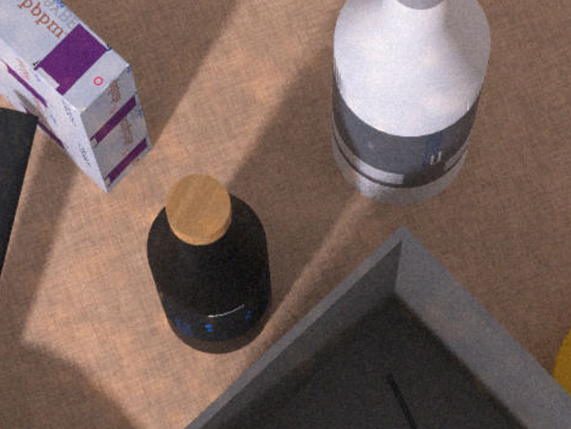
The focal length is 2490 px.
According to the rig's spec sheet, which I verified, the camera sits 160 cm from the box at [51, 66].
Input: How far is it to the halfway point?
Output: 80 cm
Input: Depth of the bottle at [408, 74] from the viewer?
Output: 153.3 cm
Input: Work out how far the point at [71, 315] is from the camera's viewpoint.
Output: 178.8 cm
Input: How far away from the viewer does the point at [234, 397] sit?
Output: 155.6 cm
